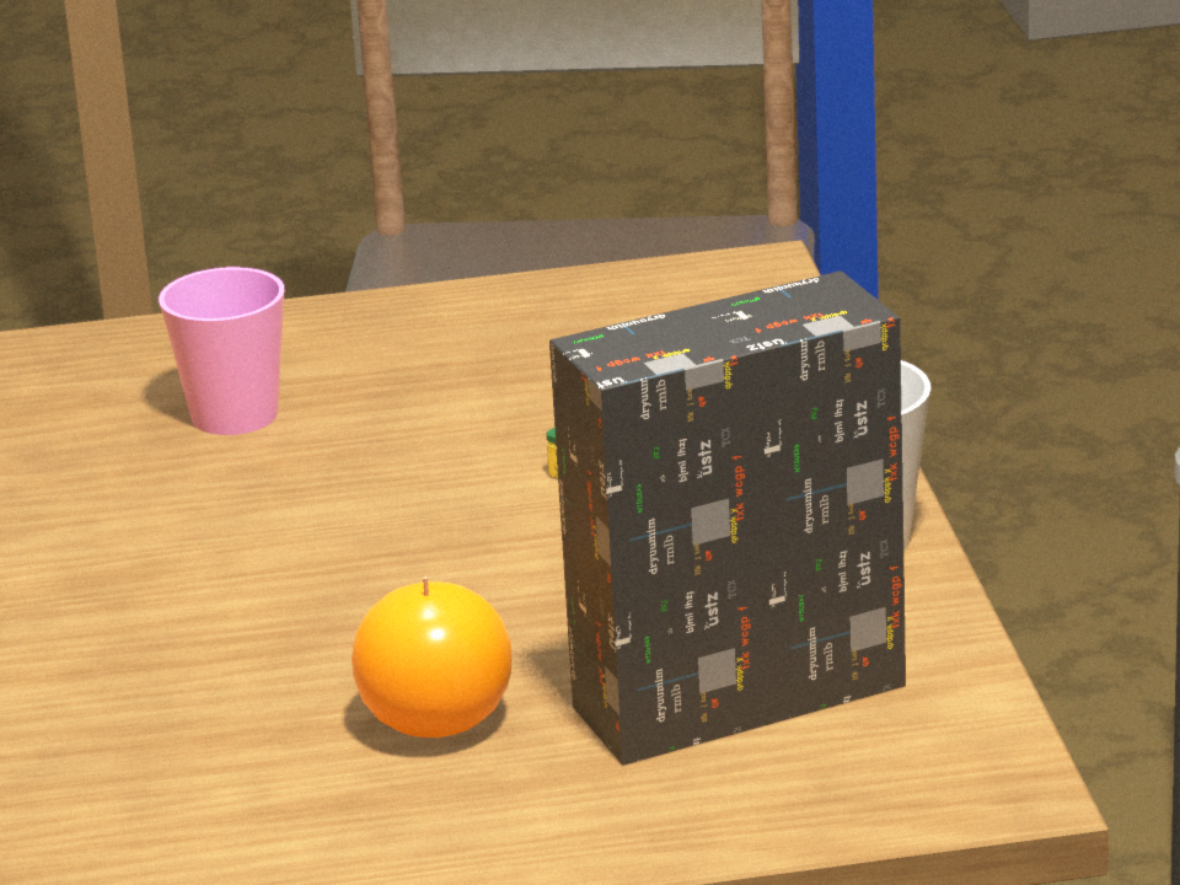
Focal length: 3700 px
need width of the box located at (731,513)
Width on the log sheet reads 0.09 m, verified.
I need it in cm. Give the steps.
Real size = 9.0 cm (given)
There's nothing to calculate: the width is 9.0 cm.
